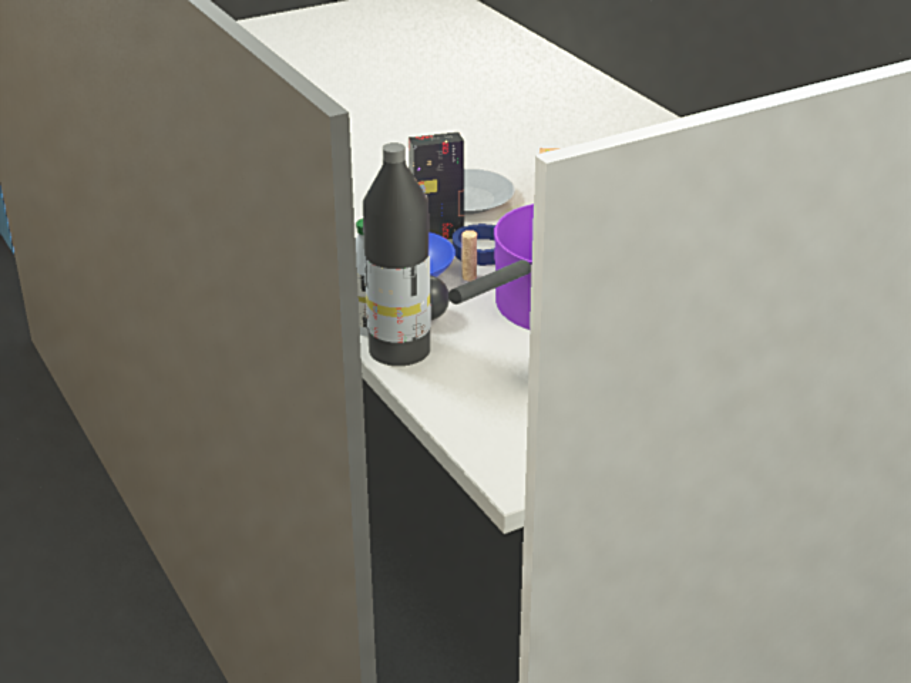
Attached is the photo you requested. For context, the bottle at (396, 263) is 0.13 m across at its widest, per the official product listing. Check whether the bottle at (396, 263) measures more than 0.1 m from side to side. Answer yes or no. Yes
